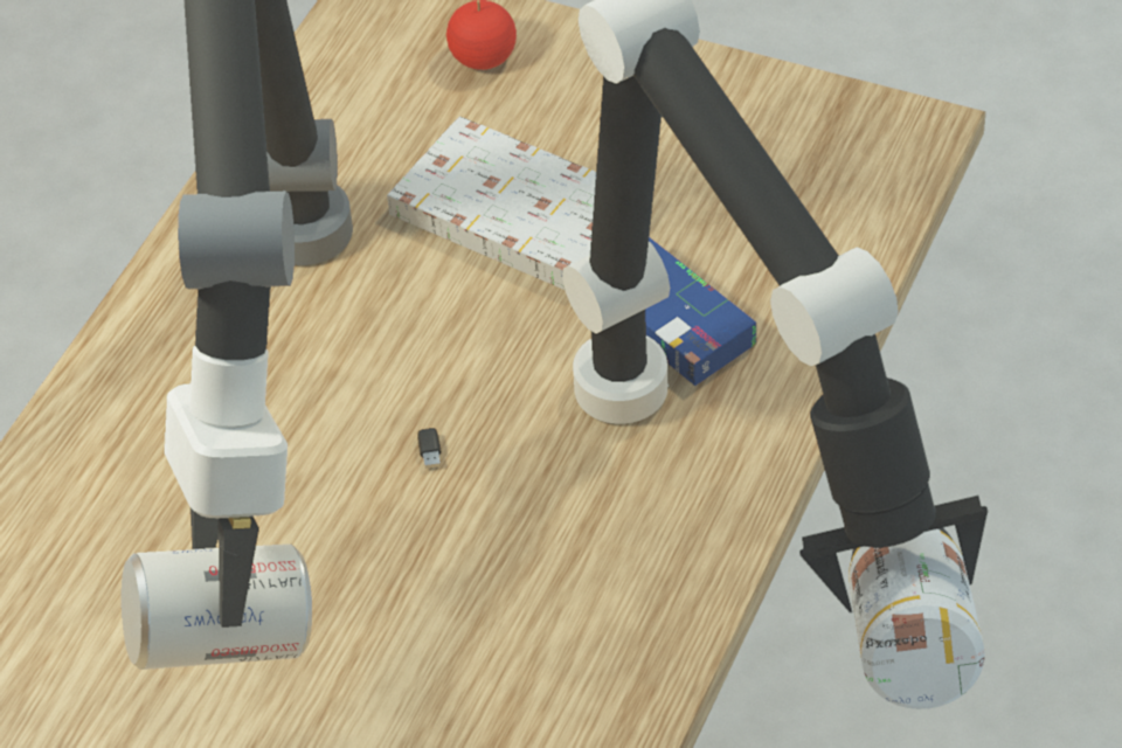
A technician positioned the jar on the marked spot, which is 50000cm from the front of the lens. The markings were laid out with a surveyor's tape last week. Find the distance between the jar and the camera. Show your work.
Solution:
50000cm can't be right, so I'll go by the picture.
Actual size ≈ 11.2 cm
Edges: (897, 546), (935, 706)
Size in pixels = sqrt((935 - 897)^2 + (706 - 546)^2) = 164 px
Focal length ≈ 2830 px
Depth = focal length * actual size / size in pixels = 2830 * 11.2 / 164 = 193.3 cm
